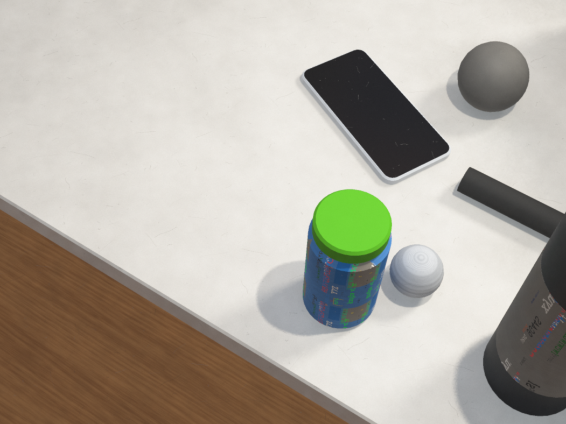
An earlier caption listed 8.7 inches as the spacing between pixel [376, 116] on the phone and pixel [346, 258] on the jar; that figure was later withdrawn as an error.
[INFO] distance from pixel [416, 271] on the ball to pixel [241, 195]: 7 inches
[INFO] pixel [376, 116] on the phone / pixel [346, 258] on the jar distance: 9.7 inches
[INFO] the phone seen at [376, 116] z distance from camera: 28.3 inches
